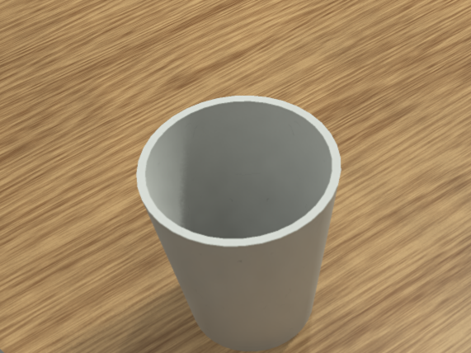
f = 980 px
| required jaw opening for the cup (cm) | 6.6 |
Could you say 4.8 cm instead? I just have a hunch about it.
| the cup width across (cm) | 6.6 |
